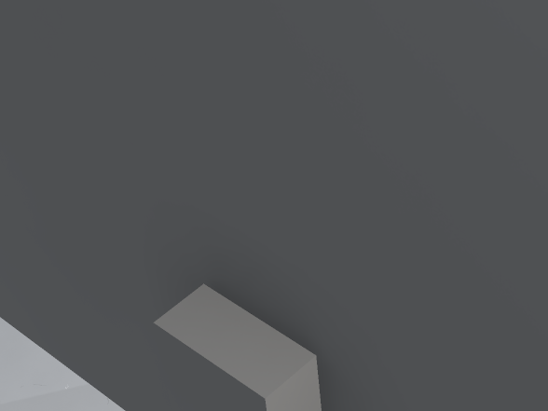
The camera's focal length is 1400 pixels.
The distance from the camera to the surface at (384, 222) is 40 centimeters.
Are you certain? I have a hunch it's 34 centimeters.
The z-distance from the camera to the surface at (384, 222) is 40 centimeters.
